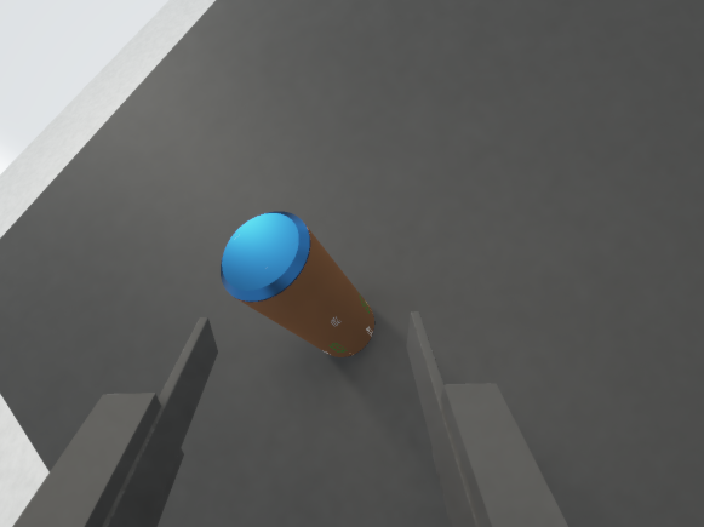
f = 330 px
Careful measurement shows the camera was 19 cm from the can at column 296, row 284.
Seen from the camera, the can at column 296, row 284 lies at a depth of 19 cm.
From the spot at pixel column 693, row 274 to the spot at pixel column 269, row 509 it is 38.3 cm.
